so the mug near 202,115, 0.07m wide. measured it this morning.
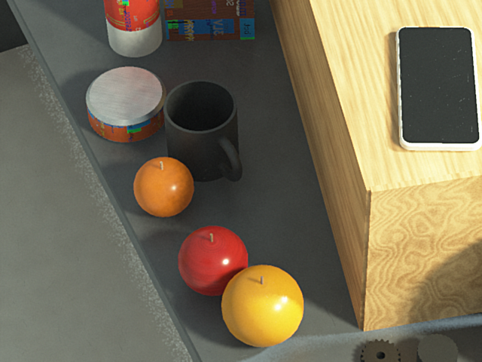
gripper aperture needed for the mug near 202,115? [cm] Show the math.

Actual size = 7.0 cm (your figure)
There's nothing to calculate: the width is 7.0 cm.
